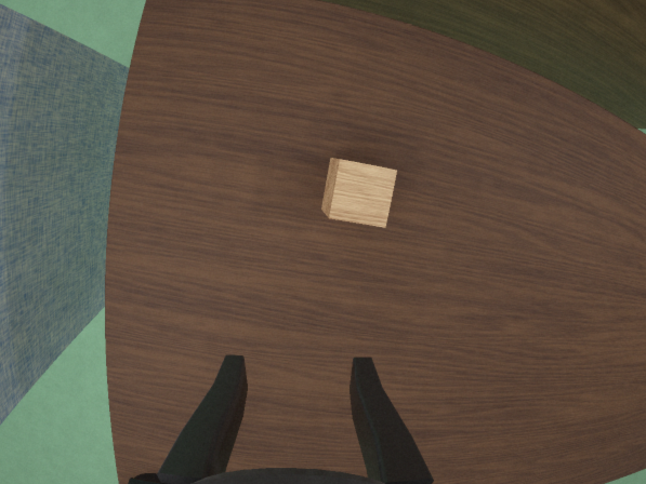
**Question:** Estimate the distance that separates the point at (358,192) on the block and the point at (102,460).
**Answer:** 179.7 cm

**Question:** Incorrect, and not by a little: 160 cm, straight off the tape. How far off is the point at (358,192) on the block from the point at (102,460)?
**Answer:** 160 cm

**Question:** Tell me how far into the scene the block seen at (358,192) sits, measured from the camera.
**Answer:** 28.4 cm

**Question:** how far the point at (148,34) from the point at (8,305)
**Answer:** 48 cm

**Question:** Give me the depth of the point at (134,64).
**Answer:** 27.7 cm

